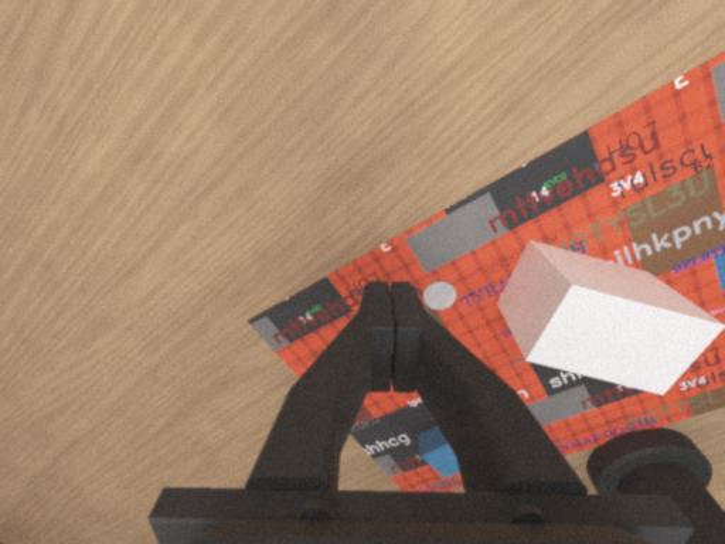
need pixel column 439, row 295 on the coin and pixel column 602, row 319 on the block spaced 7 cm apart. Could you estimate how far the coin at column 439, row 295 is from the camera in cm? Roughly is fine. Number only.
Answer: 25
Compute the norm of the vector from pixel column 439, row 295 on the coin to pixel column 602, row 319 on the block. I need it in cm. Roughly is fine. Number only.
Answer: 10
